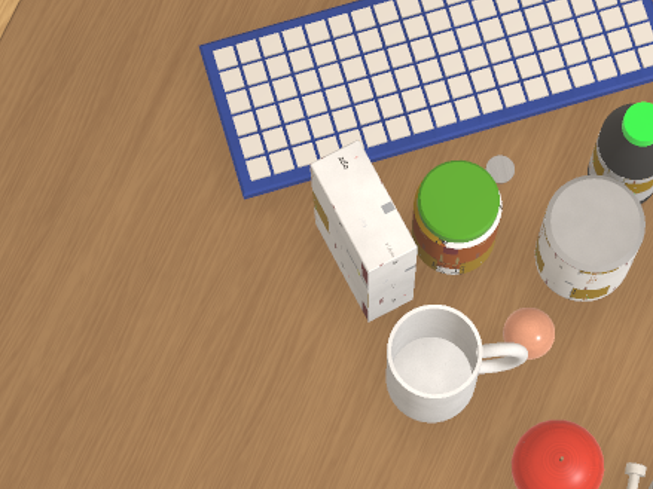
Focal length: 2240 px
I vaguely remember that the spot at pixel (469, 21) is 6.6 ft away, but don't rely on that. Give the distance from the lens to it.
About 5.8 ft
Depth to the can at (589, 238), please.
About 5.4 ft
